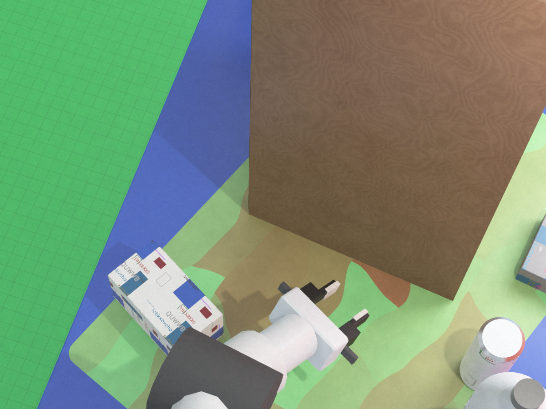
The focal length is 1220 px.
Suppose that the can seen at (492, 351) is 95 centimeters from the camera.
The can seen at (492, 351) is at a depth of 95 centimeters.
